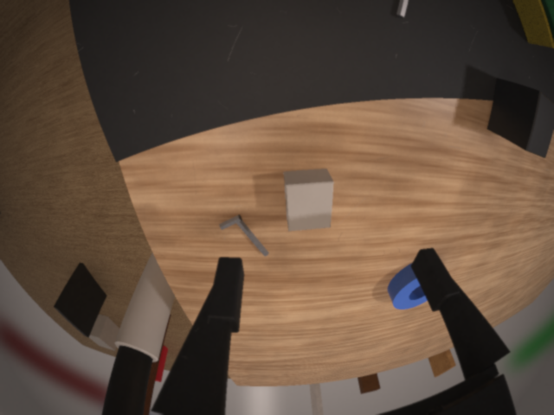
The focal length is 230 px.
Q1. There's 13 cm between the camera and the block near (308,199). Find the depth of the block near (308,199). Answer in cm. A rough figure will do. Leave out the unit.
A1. 13

